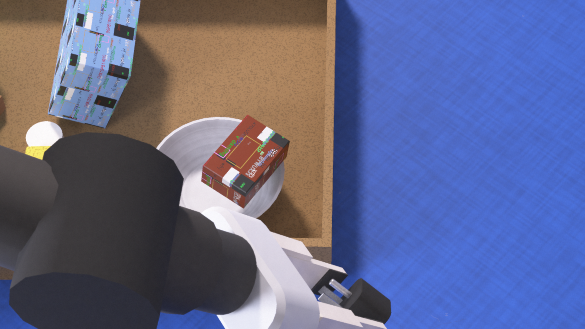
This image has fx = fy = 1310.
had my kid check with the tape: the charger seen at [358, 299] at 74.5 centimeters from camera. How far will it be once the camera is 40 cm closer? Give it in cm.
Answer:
34.5 cm.
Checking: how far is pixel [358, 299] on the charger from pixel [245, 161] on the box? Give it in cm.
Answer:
About 33.2 cm.
